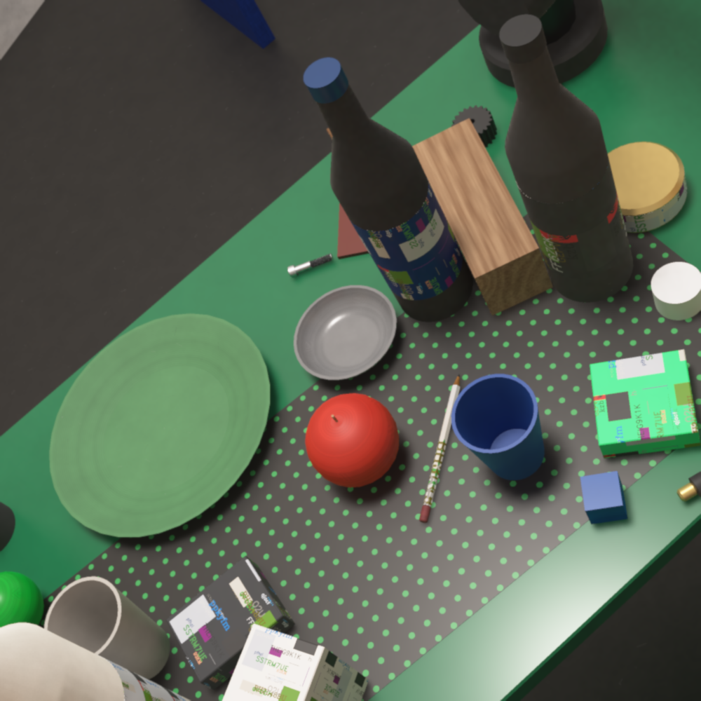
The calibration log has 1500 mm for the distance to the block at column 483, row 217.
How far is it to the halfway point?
750 mm
